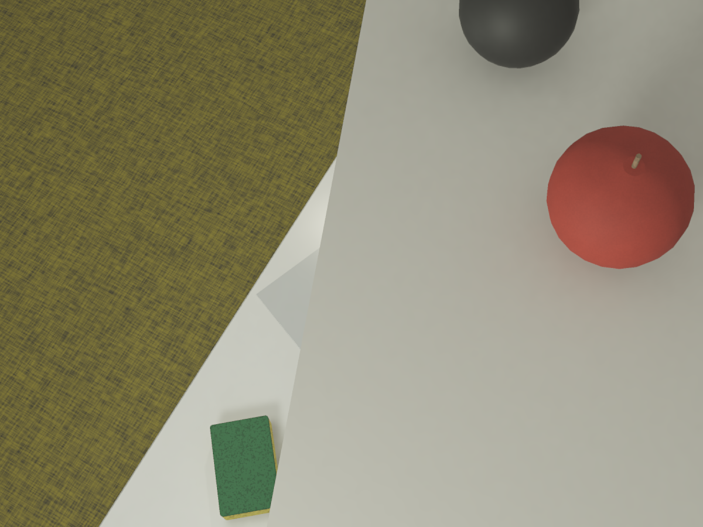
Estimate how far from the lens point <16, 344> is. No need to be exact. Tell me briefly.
The distance from the camera to point <16, 344> is 192 cm.
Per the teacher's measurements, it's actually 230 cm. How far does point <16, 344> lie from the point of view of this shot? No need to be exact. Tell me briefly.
The camera sees point <16, 344> at a depth of 230 cm.
